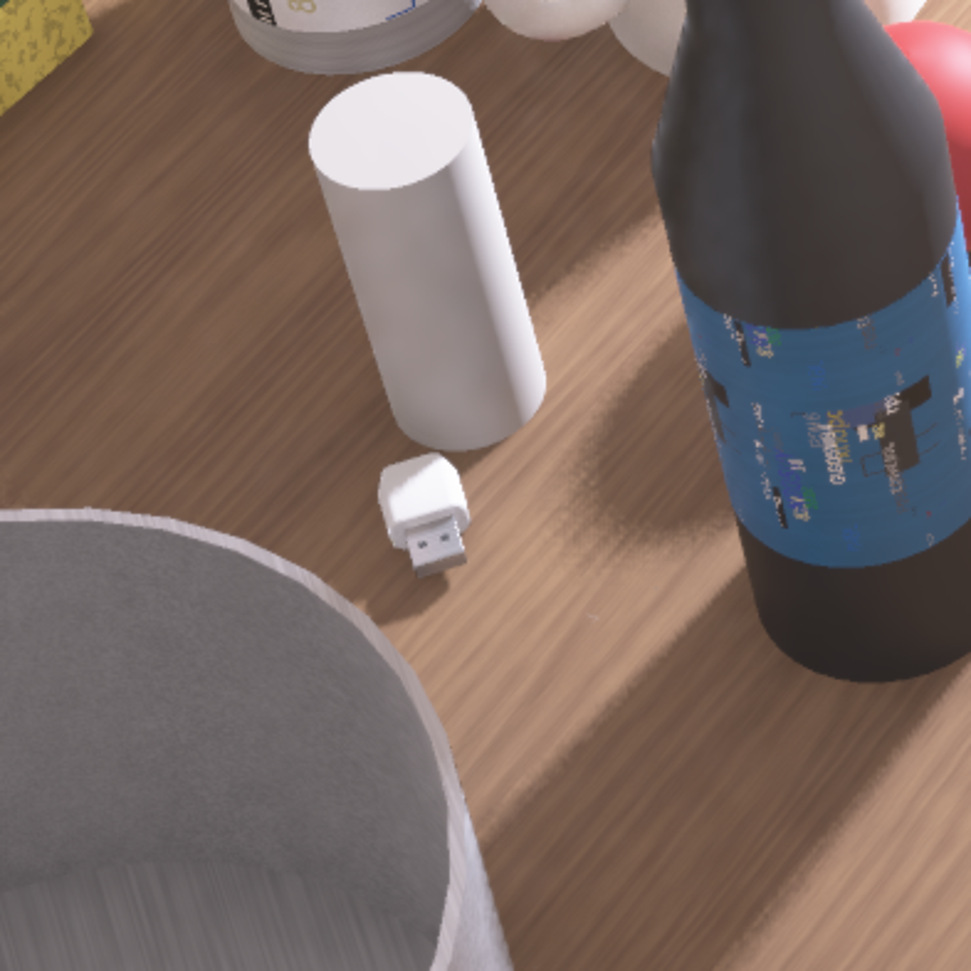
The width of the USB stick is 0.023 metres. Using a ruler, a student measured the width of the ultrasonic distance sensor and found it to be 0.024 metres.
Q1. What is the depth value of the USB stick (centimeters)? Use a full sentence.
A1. Relative to the camera, the USB stick sits at a depth of 130.7 cm.

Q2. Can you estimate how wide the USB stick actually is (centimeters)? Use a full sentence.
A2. The USB stick measures 2.3 cm across.

